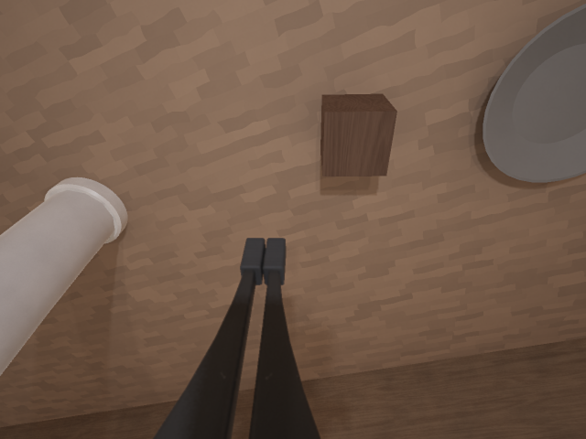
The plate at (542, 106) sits 11.7in from the camera.
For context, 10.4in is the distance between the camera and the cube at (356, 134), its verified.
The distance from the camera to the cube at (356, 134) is 10.4in.
